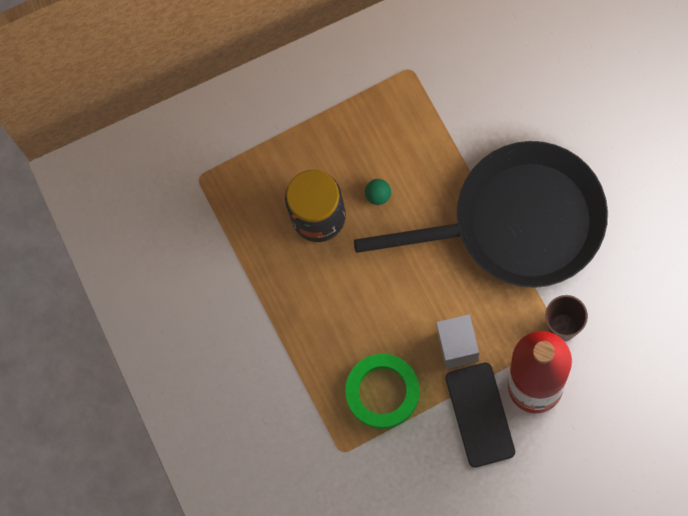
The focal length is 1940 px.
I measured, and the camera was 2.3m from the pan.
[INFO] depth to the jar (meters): 2.2
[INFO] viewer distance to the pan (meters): 2.3
